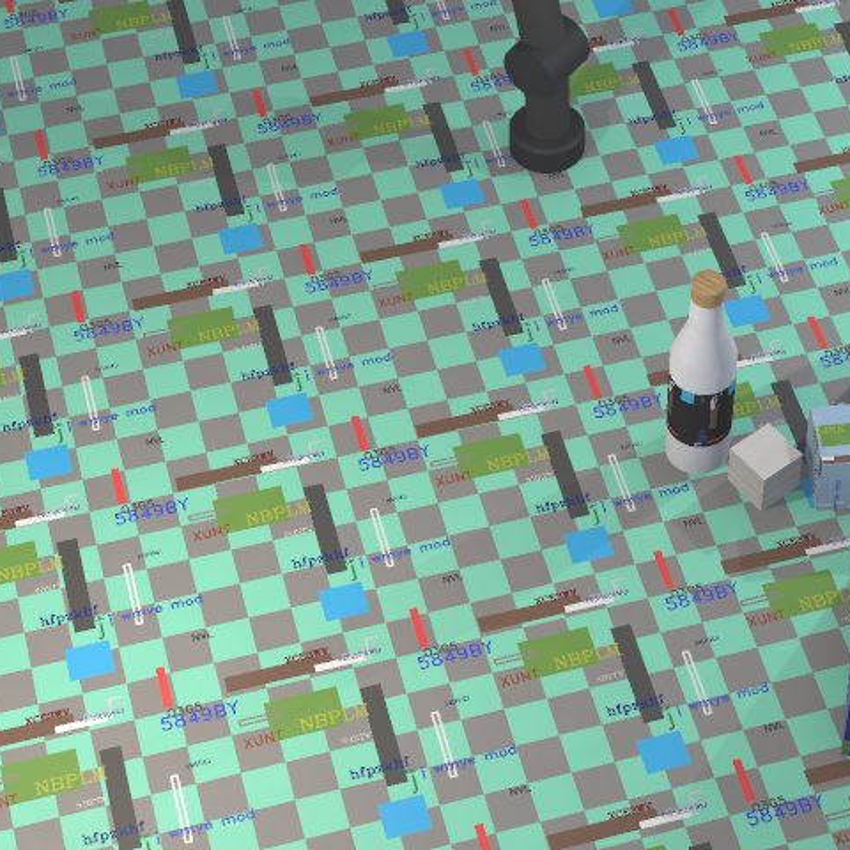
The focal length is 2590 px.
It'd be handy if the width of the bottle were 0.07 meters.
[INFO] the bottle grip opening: 0.06 meters
